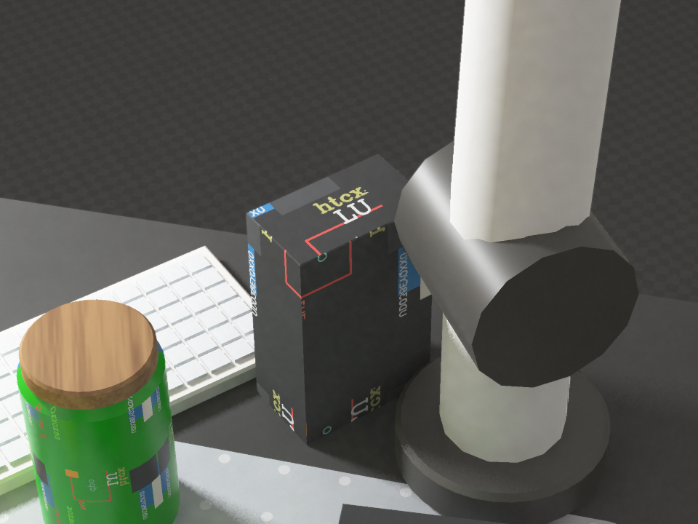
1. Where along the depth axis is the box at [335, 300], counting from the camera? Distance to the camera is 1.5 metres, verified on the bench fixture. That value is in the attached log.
1.5 metres.
